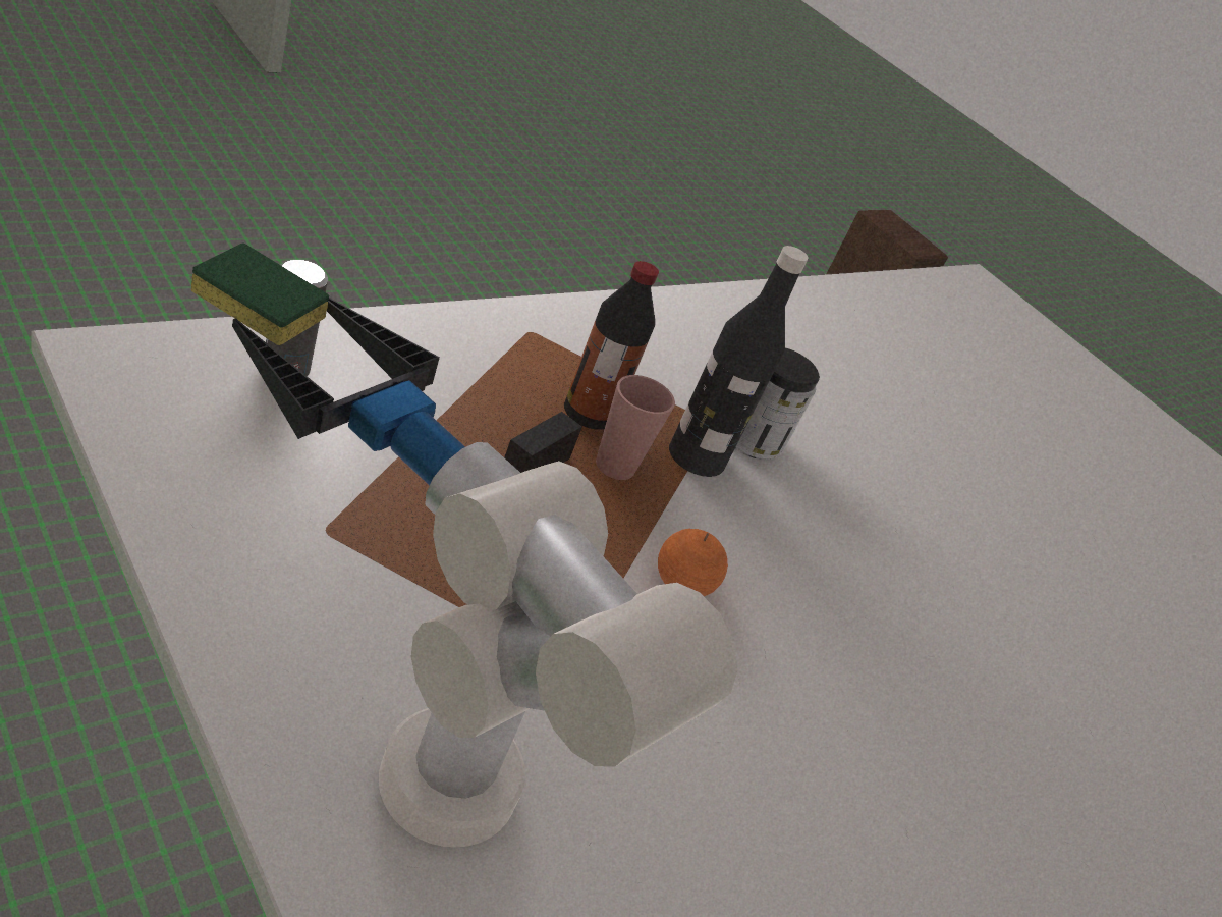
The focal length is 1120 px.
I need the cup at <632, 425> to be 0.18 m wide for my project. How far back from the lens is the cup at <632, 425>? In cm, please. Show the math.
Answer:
Actual span ≈ 5.9 cm
Endpoints: (608, 416), (654, 439)
Apparent span = √((654 − 608)² + (439 − 416)²) = 51 px
Depth = focal length × actual span / apparent span = 1120 × 5.9 / 51 = 129.6 cm
